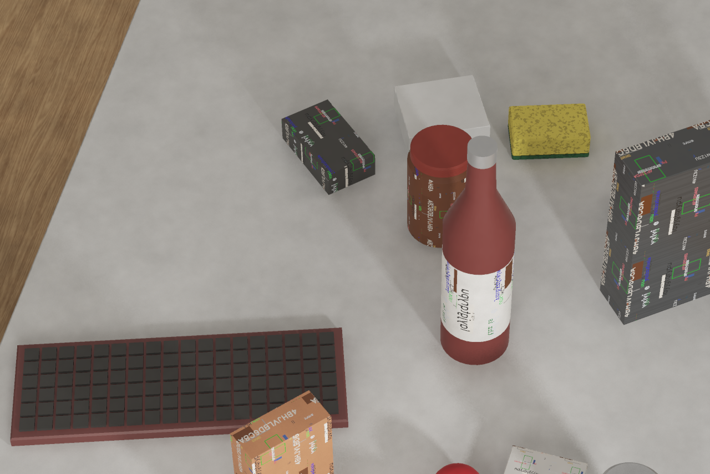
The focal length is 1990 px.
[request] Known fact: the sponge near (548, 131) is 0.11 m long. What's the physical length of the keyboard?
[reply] 0.41 m.
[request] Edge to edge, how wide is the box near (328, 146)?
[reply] 0.08 m
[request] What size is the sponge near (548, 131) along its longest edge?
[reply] 0.11 m.
